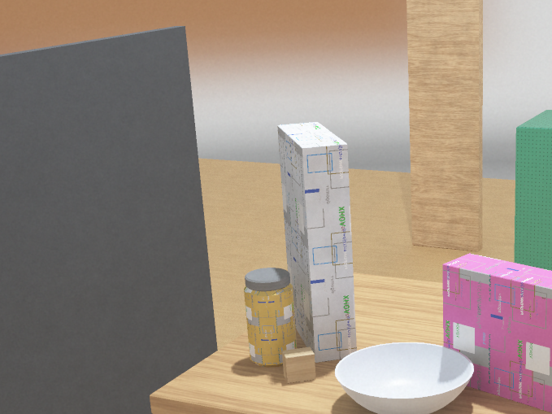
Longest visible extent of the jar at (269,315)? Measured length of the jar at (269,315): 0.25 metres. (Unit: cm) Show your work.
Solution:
True size ≈ 25.0 cm (from the question)
So the length is 25.0 cm.
